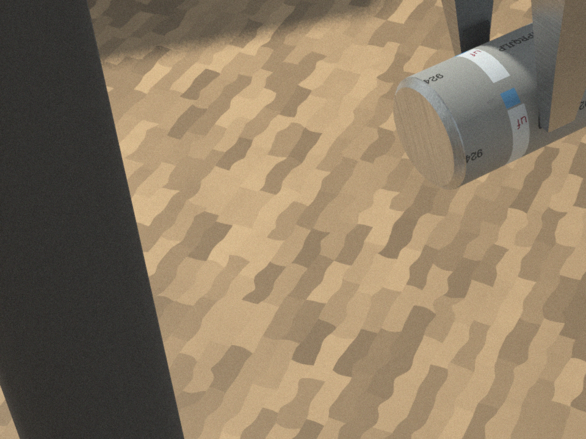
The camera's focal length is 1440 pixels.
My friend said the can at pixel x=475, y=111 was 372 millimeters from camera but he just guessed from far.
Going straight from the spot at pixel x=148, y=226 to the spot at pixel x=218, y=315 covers 126 millimeters.
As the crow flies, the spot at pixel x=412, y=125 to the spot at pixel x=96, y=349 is 347 millimeters.
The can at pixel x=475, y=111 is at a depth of 758 millimeters.
